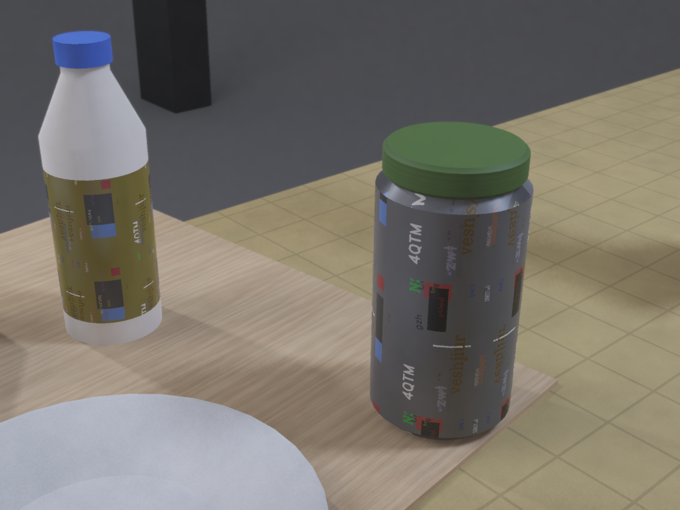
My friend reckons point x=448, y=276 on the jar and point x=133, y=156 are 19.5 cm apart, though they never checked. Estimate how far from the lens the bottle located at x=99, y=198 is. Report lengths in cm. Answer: 50.3
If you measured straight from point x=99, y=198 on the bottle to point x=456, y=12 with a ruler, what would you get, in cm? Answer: 408.3
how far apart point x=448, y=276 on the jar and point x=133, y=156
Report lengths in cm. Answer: 19.7
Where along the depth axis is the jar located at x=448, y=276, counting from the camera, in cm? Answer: 41.8
